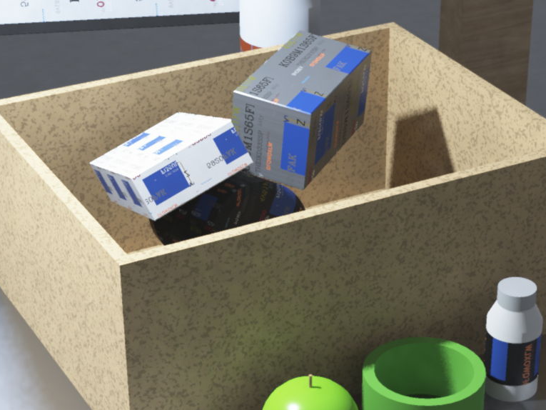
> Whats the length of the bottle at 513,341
Probably 0.1 metres.
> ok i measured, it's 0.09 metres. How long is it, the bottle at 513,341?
0.09 metres.
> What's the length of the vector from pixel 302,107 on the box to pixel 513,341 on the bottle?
I get 0.23 metres.
